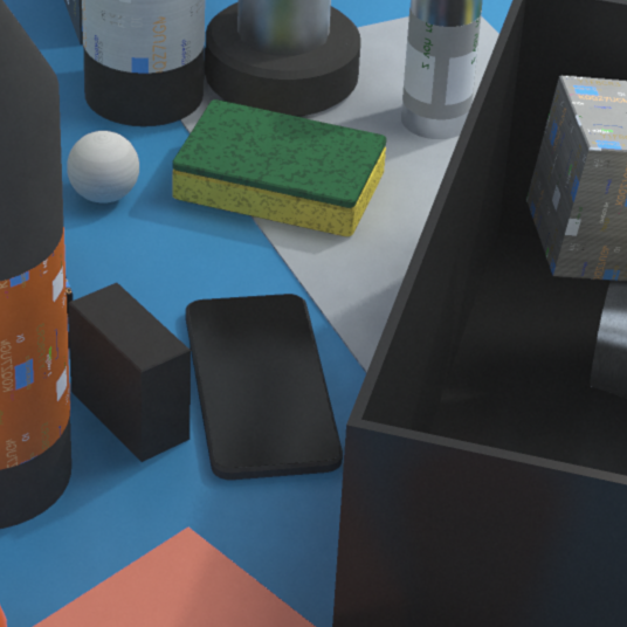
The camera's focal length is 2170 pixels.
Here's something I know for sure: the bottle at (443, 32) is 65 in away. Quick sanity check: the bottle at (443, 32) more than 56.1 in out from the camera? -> yes
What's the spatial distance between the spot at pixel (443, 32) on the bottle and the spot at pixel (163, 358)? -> roughly 16.3 in
